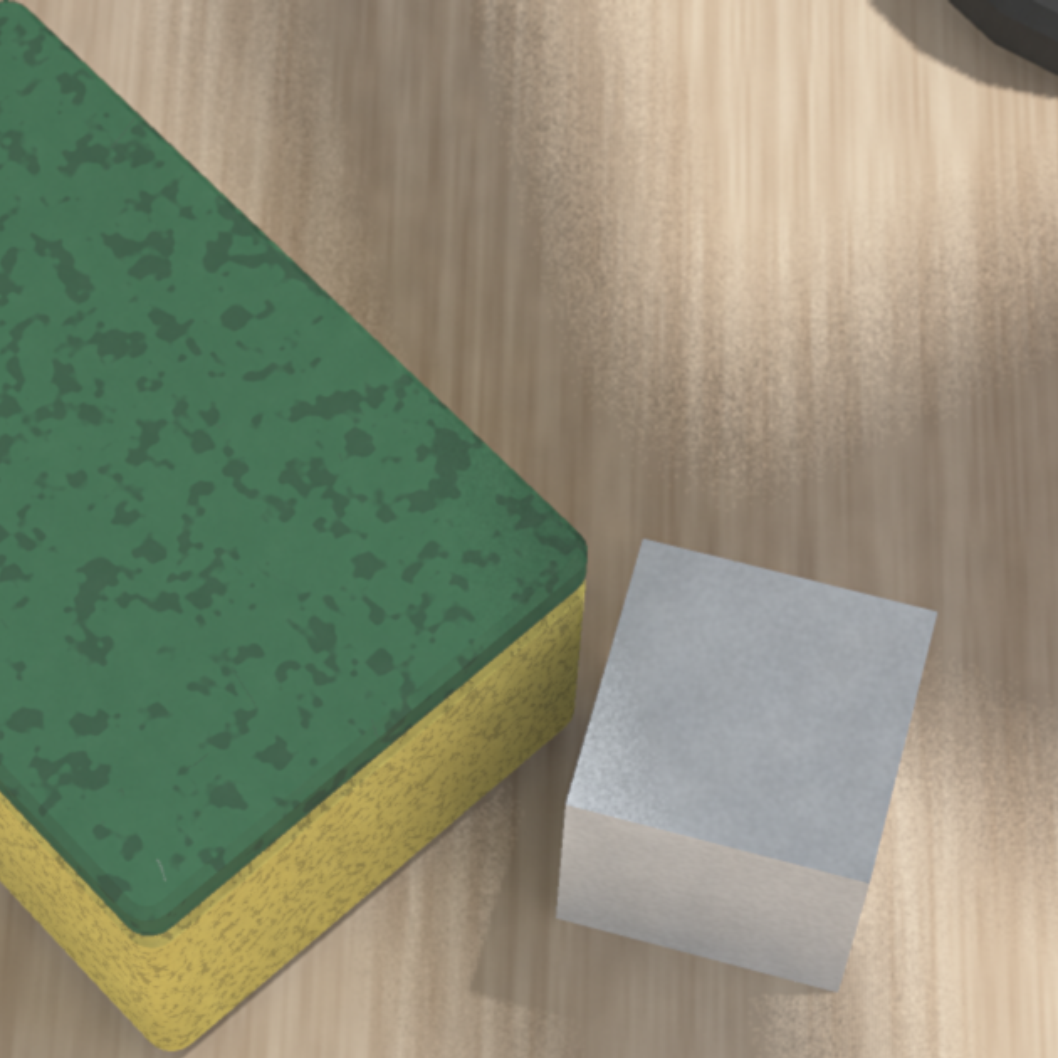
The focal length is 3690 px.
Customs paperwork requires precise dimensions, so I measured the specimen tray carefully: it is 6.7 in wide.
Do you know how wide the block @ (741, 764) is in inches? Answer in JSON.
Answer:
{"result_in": 1.2}
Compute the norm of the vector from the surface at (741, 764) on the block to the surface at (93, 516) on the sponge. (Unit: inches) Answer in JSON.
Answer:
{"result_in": 2.6}
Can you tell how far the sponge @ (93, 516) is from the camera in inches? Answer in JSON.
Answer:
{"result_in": 13.9}
